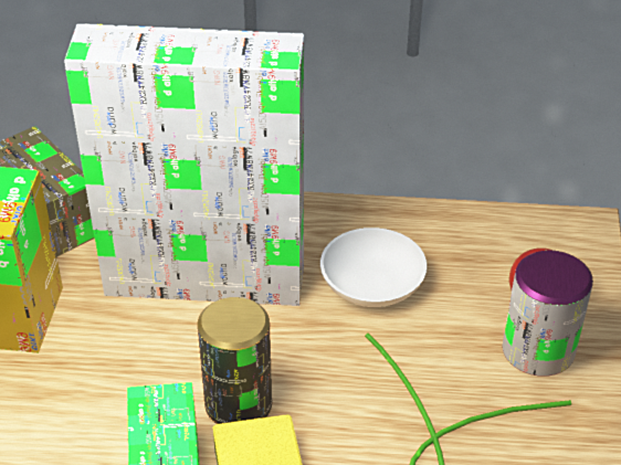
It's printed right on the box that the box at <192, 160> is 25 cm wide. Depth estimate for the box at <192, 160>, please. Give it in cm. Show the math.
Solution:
Real span = 25.0 cm (as stated)
Opposite edges: (82, 165), (303, 165)
Apparent span = 303 − 82 = 221 px
Focal length ≈ 1250 px
Distance = focal length × real span / apparent span = 1250 × 25.0 / 221 = 141.4 cm
